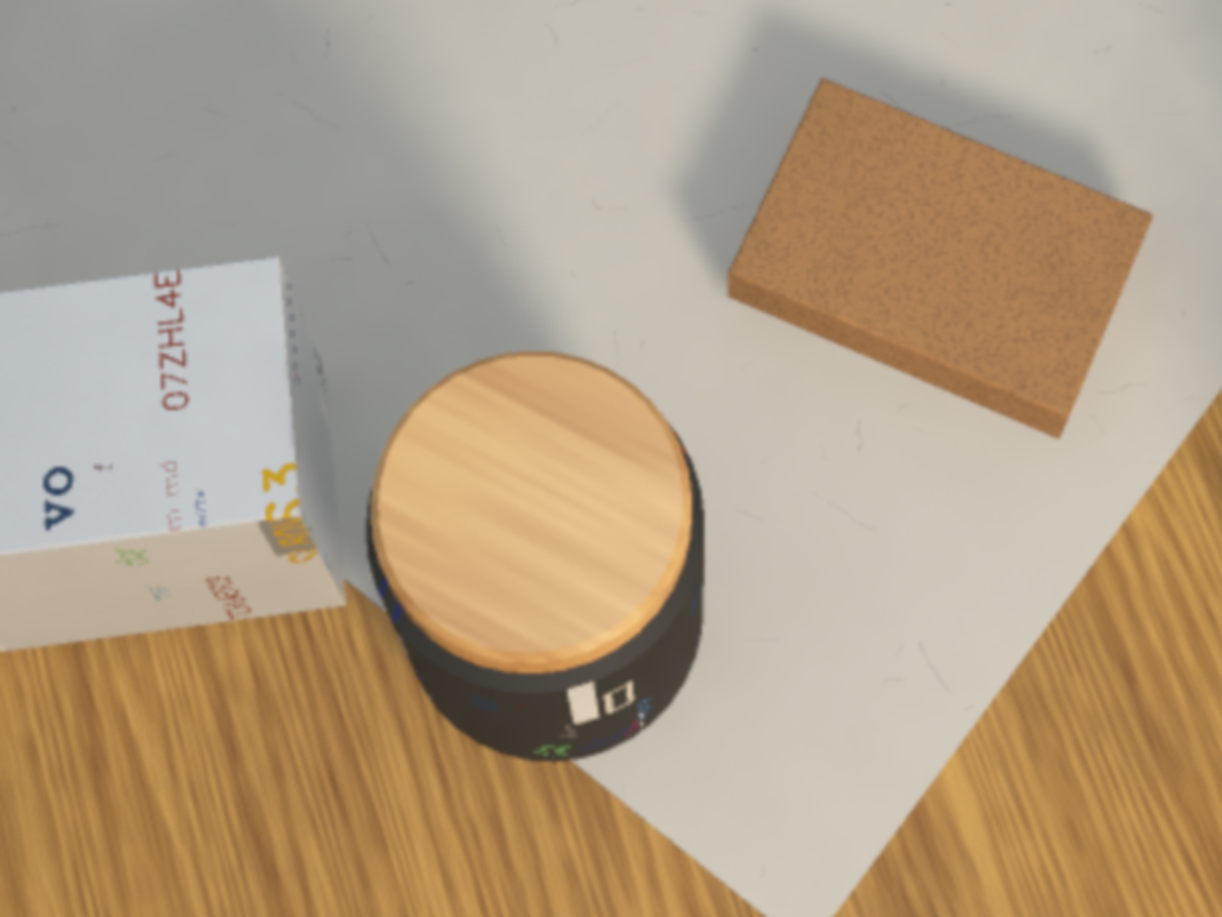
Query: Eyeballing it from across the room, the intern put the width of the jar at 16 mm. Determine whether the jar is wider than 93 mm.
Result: no
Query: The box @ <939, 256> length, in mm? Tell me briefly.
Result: Estimated 100 mm.
